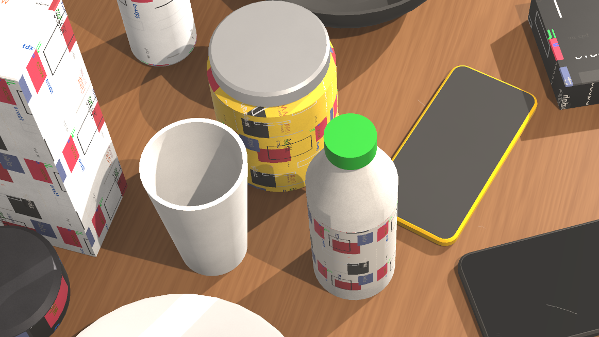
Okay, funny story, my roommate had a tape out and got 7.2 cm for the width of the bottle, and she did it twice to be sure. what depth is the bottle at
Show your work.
Real size ≈ 7.2 cm (your figure)
Edge pixels: (307, 206), (397, 206)
Size in pixels = 397 - 307 = 90 px
Focal length ≈ 1110 px
Depth = focal length × real size / size in pixels = 1110 × 7.2 / 90 = 88.8 cm
